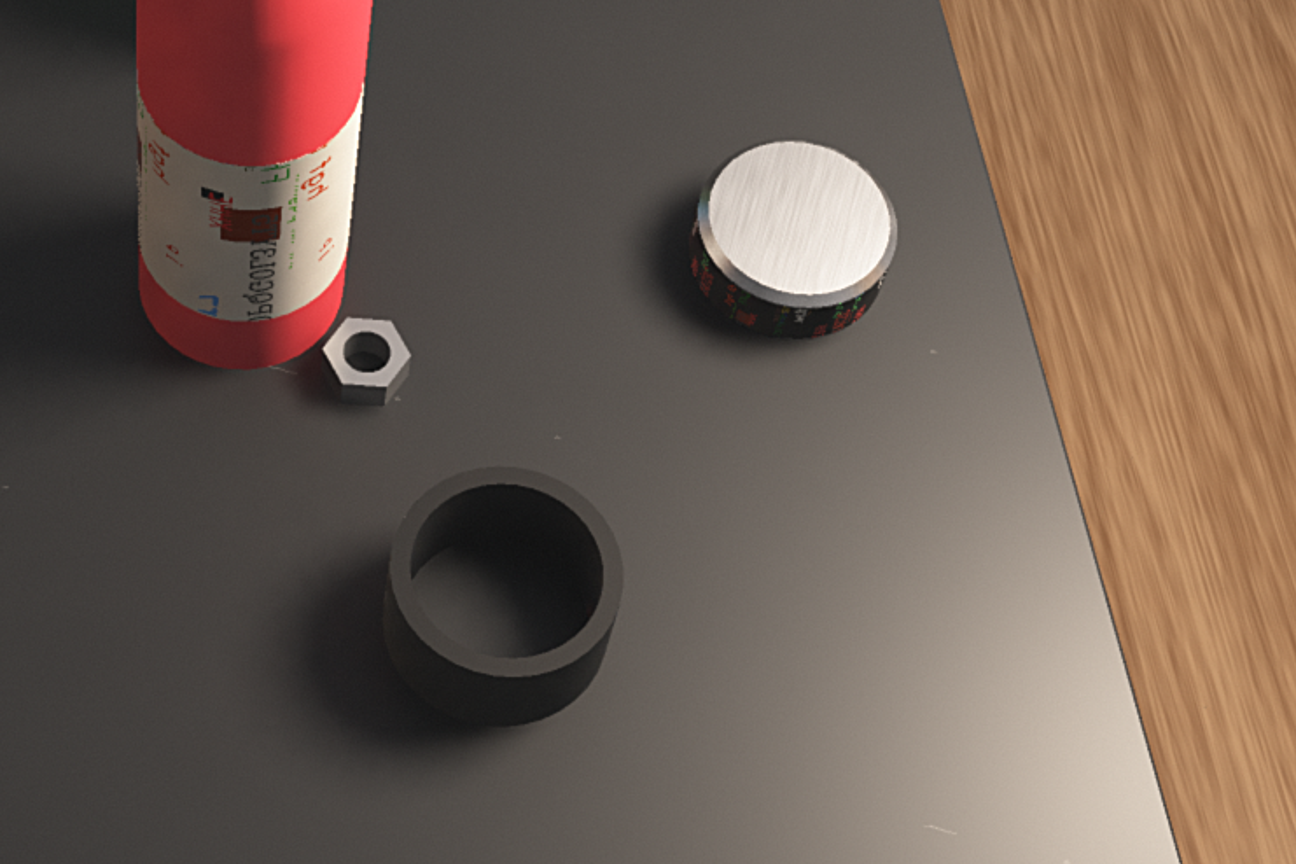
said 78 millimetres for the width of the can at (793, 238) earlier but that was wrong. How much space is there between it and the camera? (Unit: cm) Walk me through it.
True size ≈ 8.3 cm
Edge pixels: (699, 204), (884, 274)
Apparent size = sqrt((884 - 699)^2 + (274 - 204)^2) = 198 px
Focal length ≈ 3080 px
Depth = focal length * true size / apparent size = 3080 * 8.3 / 198 = 129.1 cm
